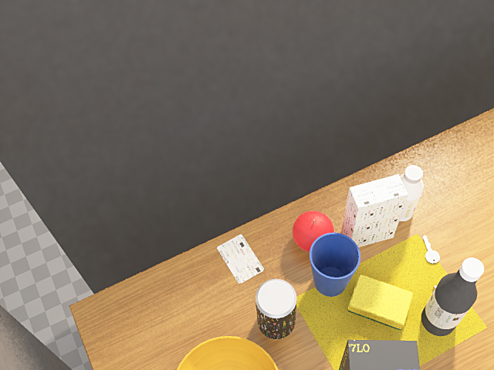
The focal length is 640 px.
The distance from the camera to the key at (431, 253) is 1.169 m.
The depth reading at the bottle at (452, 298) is 0.967 m.
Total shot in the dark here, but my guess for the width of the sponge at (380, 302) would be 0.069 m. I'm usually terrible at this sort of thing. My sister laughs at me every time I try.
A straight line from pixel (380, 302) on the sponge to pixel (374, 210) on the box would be 0.163 m long.
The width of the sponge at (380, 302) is 0.067 m.
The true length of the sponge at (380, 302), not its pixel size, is 0.095 m.
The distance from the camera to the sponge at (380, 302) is 1.098 m.
